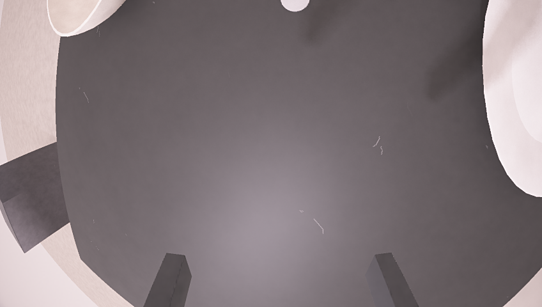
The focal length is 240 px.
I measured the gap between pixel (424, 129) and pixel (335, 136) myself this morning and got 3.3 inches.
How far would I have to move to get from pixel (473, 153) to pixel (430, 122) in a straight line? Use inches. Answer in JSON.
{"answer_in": 2.4}
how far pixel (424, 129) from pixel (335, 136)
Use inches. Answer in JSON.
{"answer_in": 3.3}
